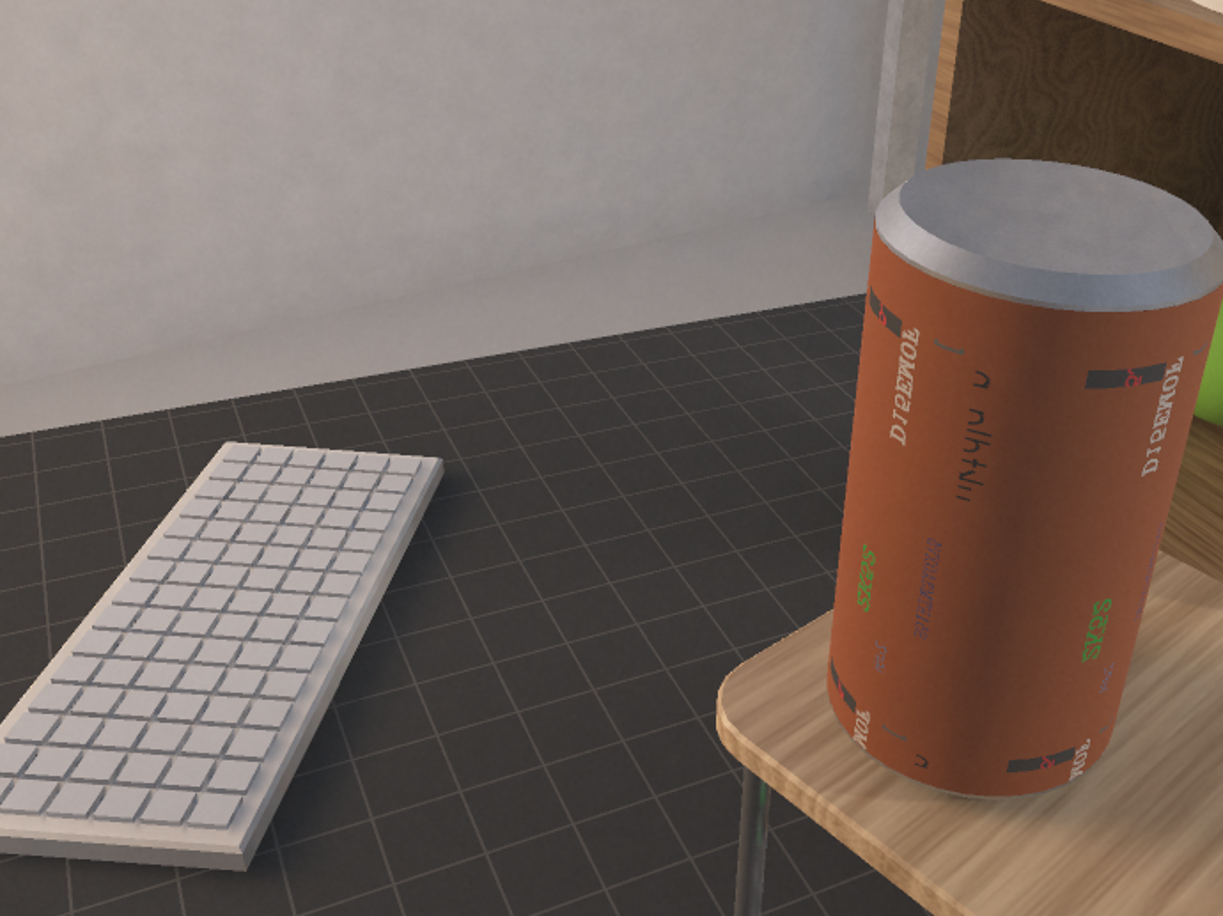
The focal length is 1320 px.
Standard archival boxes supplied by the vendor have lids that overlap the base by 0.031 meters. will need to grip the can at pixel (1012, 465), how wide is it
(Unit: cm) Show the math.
Depth ≈ 25.6 cm
Edges: (852, 439), (1165, 517)
Apparent size = √((1165 - 852)² + (517 - 439)²) = 323 px
Real size = depth · apparent size / focal length = 25.6 · 323 / 1320 = 6.3 cm
